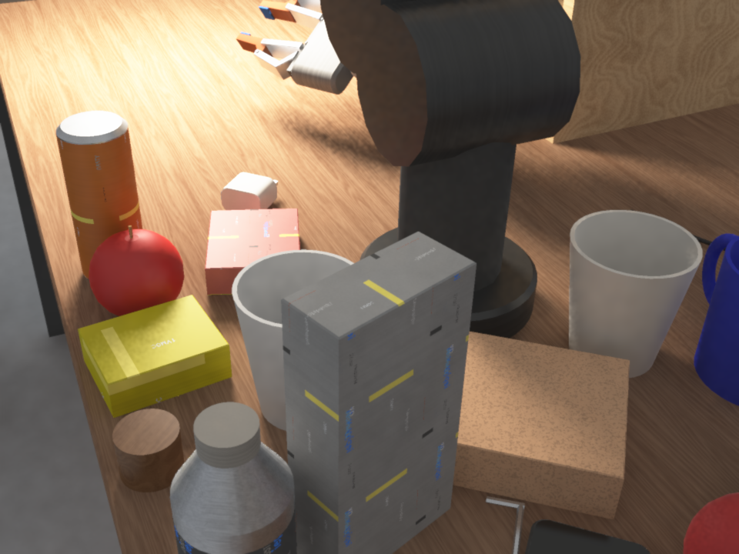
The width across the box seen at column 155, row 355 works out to 9.2 centimetres.
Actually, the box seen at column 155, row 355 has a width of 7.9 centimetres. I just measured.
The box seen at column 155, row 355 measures 7.9 centimetres across.
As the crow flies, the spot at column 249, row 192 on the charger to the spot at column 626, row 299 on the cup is 31.5 centimetres.
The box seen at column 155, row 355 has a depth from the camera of 52.7 centimetres.
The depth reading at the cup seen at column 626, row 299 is 51.5 centimetres.
